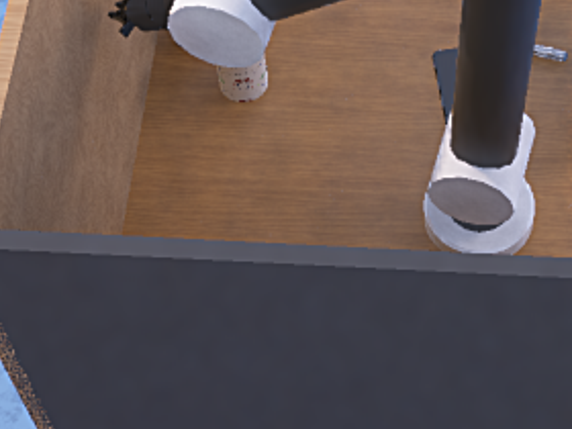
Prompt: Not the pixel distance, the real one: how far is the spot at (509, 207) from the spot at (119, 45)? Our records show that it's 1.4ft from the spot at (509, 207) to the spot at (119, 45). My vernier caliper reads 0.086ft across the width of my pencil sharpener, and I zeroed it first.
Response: 1.4ft

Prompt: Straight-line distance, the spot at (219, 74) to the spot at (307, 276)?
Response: 2ft

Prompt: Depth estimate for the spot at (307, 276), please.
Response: 3.8ft

